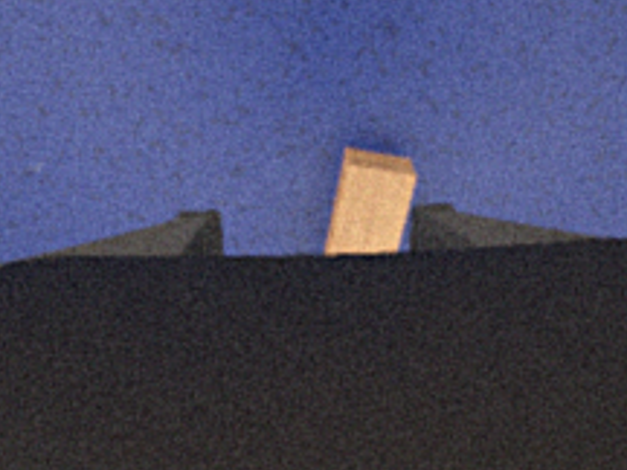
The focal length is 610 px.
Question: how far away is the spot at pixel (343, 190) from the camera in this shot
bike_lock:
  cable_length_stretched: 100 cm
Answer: About 16.9 cm.

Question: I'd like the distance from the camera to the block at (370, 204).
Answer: About 17.1 cm.

